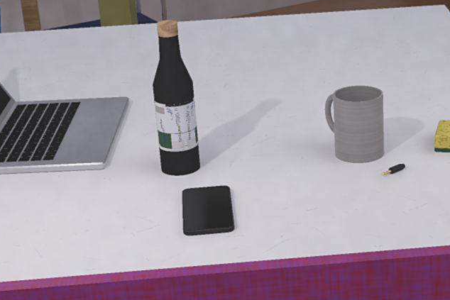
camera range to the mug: 1.75 m.
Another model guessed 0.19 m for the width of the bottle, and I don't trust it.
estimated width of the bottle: 0.06 m.
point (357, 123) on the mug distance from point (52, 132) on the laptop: 0.52 m.
